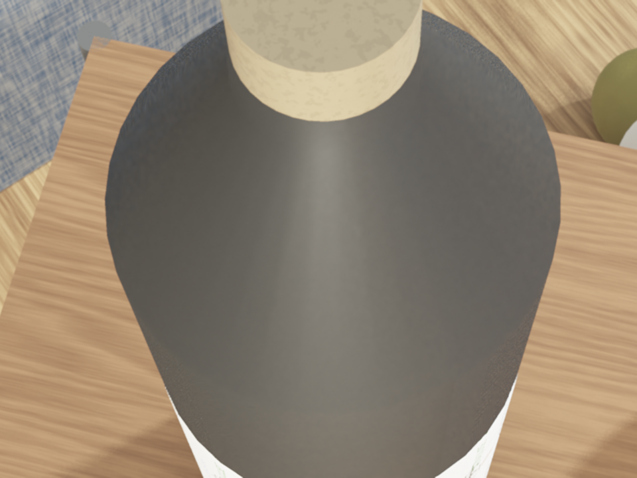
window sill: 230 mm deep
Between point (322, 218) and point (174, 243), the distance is 34 mm.
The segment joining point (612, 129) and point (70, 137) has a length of 329 mm.
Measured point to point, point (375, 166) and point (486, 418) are 110 mm apart.
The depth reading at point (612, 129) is 793 mm.
